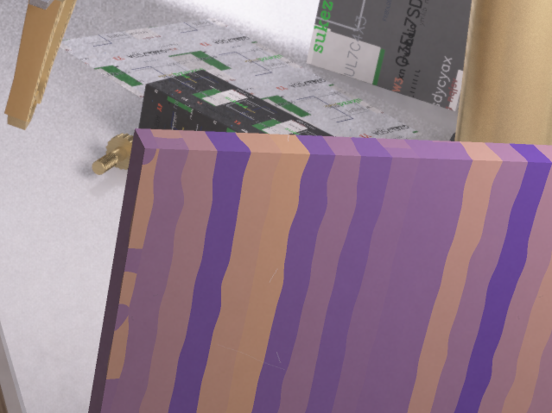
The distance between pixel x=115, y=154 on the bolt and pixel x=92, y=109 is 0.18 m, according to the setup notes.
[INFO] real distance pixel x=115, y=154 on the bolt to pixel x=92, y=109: 0.18 m
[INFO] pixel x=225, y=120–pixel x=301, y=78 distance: 0.408 m
